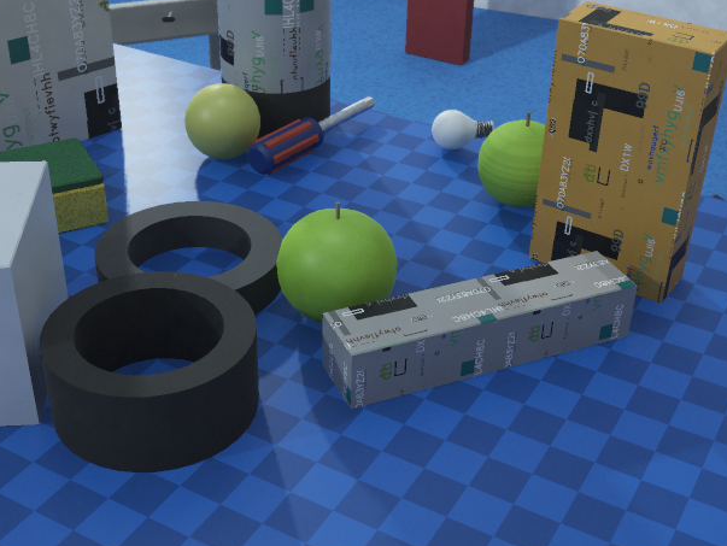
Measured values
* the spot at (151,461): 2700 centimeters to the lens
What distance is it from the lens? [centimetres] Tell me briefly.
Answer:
Roughly 52.1 centimeters. The 2700 centimeters figure must have the wrong number or unit.
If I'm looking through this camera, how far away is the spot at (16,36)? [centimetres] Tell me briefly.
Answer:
I'd estimate 75.6 centimeters.
